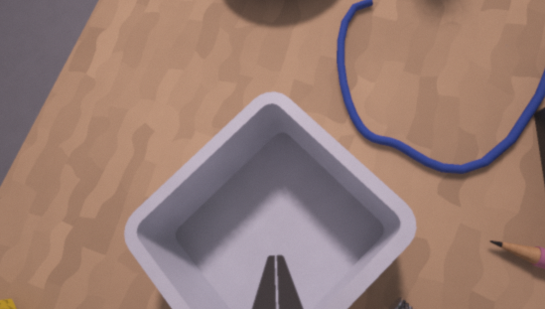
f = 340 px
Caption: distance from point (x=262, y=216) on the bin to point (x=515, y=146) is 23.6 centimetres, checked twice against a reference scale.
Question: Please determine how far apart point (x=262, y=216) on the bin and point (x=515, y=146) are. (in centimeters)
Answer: 23.6 centimetres

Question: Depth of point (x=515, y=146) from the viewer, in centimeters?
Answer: approx. 30.8 centimetres

